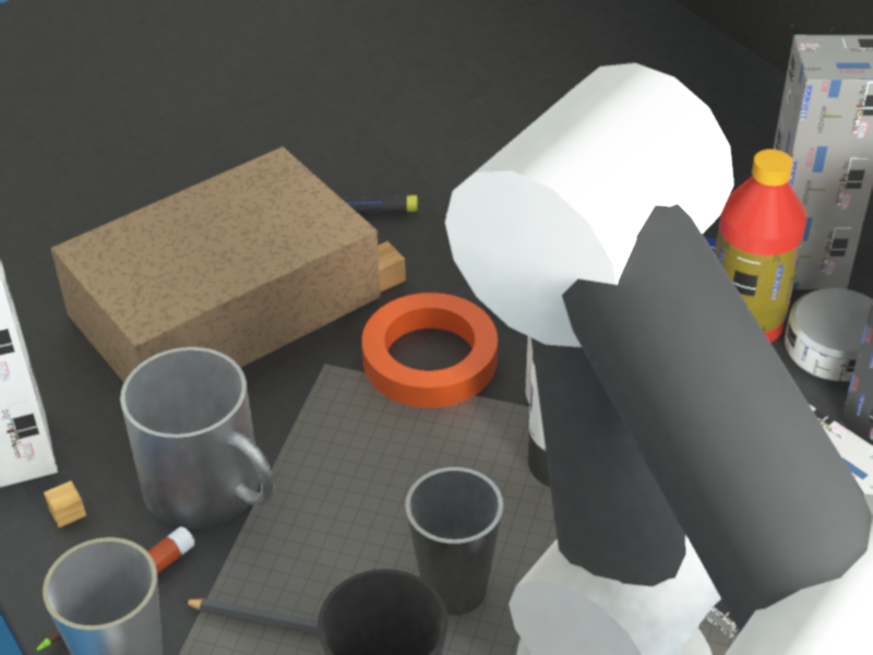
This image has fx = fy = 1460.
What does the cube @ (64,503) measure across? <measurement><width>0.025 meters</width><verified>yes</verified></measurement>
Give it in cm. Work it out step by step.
Actual span = 2.5 cm (your figure)
So the width is 2.5 cm.
